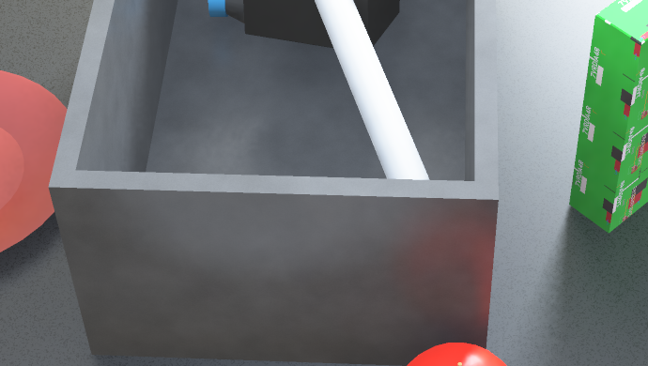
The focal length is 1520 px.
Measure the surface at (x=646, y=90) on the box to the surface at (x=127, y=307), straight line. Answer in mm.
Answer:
359 mm.
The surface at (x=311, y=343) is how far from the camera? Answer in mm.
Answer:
983 mm.
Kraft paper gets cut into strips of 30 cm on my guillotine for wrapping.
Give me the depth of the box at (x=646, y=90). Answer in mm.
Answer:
970 mm.
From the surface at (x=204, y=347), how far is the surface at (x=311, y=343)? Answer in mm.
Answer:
71 mm.
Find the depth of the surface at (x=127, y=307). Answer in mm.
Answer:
967 mm.
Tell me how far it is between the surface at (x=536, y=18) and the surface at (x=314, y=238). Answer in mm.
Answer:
391 mm.
